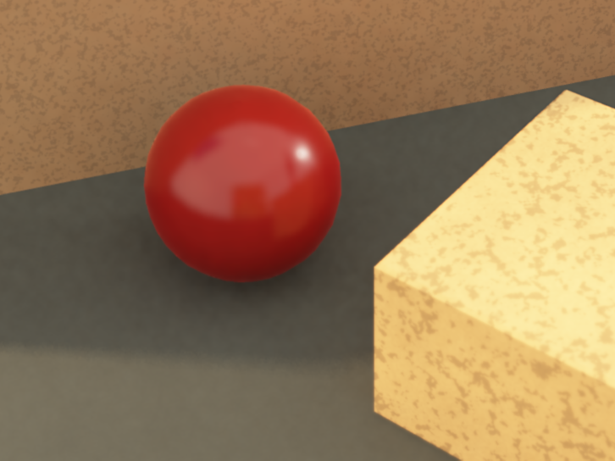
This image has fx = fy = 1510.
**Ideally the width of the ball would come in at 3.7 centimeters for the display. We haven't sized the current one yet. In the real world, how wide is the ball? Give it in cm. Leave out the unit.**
4.1

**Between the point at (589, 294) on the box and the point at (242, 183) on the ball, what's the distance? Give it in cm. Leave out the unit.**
7.6

